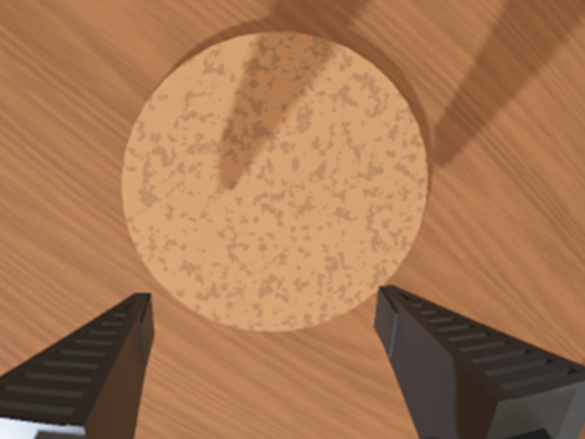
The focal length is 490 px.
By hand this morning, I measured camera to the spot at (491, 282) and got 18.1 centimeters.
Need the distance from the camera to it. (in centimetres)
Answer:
18.1
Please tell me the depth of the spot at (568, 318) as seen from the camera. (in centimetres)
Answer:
19.4
